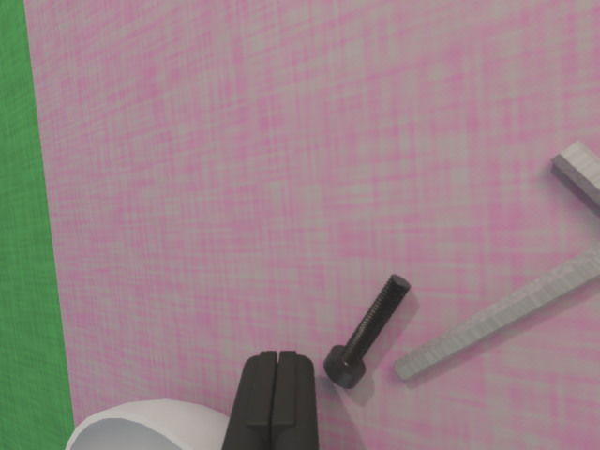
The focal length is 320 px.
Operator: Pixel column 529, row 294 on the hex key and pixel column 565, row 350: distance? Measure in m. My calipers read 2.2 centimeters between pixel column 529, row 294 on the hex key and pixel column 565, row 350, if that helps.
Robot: 0.022 m
